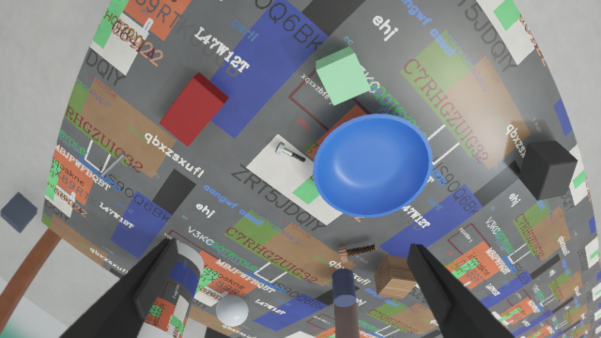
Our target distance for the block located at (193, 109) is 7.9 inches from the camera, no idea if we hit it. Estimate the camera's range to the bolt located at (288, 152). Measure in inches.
9.2 inches.
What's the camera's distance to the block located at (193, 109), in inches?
8.1 inches.
